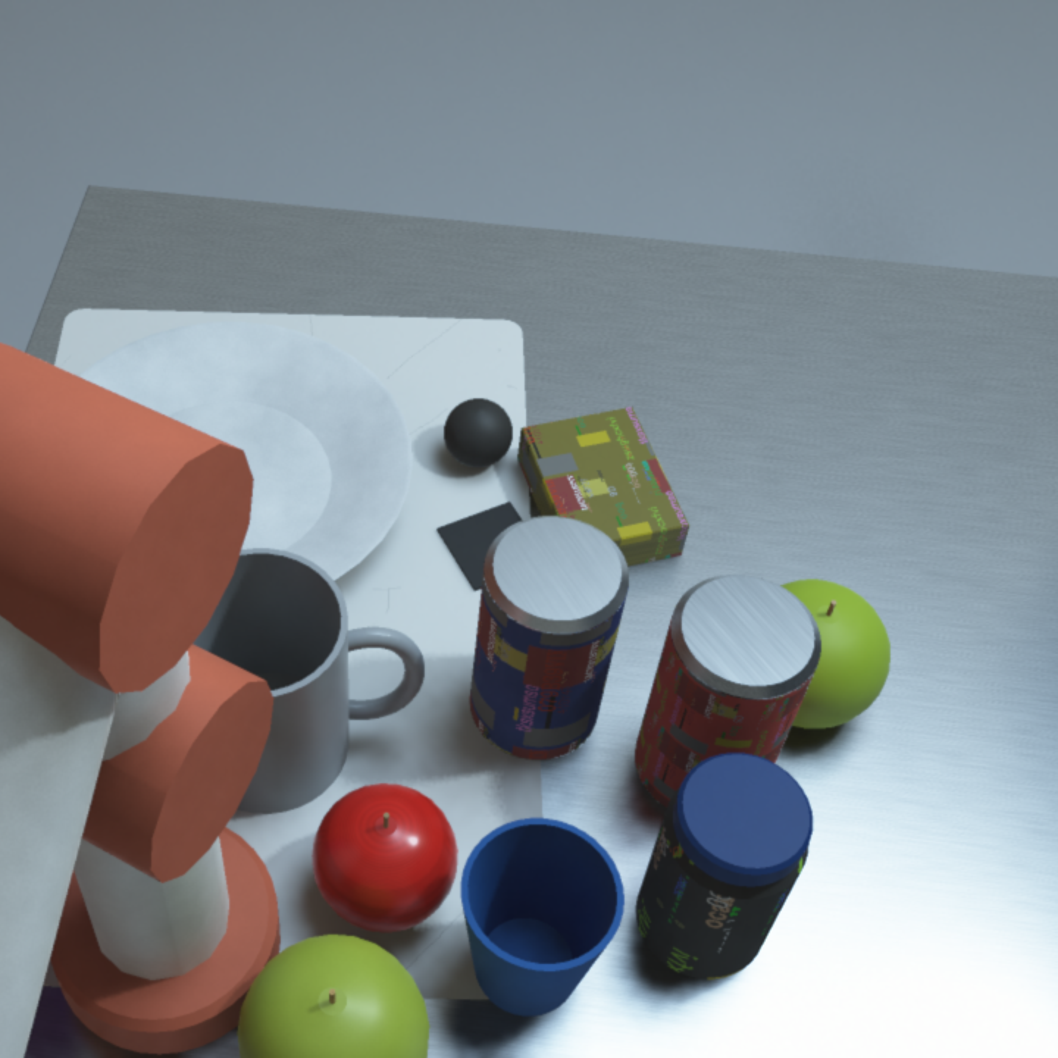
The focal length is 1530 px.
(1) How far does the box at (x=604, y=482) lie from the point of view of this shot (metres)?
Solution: 0.846 m.
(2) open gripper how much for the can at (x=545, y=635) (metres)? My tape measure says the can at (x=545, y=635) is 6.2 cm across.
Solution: 0.062 m.
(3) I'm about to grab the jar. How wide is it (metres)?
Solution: 0.058 m.
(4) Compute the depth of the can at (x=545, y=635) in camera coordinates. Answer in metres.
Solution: 0.678 m.
